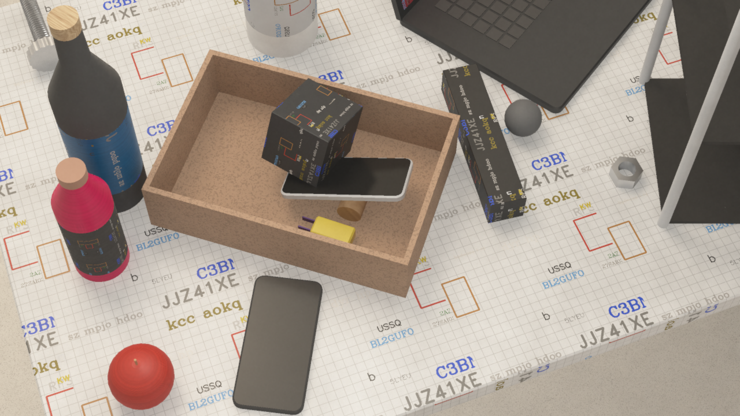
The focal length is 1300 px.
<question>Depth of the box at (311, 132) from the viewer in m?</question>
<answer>Roughly 1.4m from the viewpoint.</answer>
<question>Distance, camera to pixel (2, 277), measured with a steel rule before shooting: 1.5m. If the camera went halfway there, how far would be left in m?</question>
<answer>That would be 0.75m.</answer>
